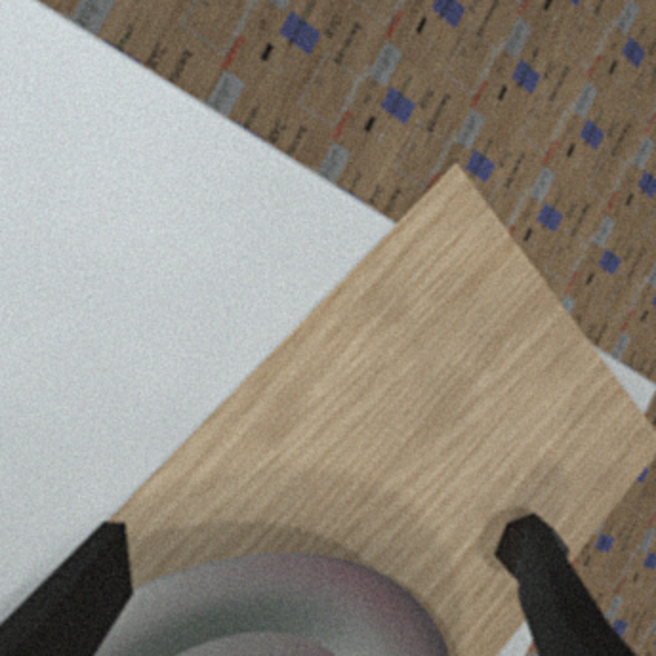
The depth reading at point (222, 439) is 25 centimeters.
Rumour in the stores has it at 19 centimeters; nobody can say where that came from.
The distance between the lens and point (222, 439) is 25 centimeters.
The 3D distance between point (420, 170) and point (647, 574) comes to 171 centimeters.
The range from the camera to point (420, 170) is 119 centimeters.
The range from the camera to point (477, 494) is 30 centimeters.
